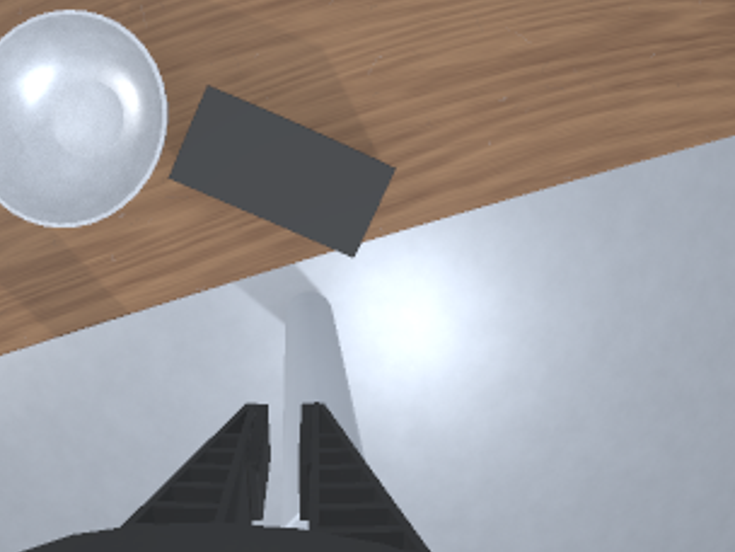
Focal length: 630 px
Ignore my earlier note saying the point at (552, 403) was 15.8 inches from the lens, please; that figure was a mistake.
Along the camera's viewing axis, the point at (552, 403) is 51.3 inches out.
